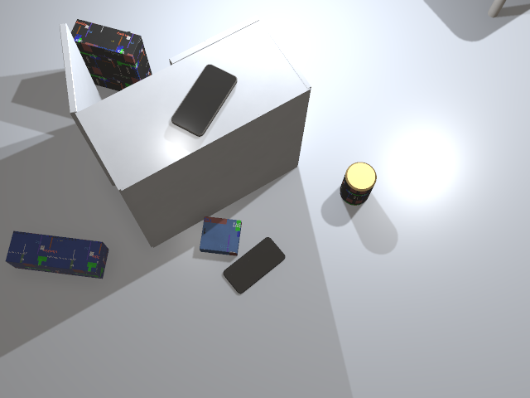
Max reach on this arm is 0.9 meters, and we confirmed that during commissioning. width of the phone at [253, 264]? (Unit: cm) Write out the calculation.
Depth ≈ 151.9 cm
Endpoints: (245, 254), (263, 276)
Size in pixels = √((263 - 245)² + (276 - 254)²) = 28 px
Focal length ≈ 640 px
True size = depth · size in pixels / focal length = 151.9 · 28 / 640 = 6.6 cm
